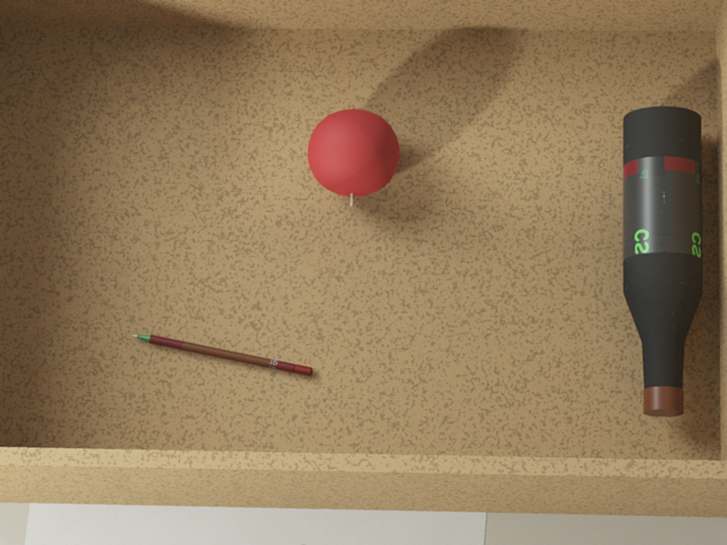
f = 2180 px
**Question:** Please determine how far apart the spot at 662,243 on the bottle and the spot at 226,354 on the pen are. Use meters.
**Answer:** 0.34 m

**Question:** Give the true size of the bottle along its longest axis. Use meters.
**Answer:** 0.24 m

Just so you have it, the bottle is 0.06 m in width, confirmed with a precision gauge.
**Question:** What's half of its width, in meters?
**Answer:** 0.03 m

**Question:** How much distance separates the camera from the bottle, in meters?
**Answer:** 1.65 m

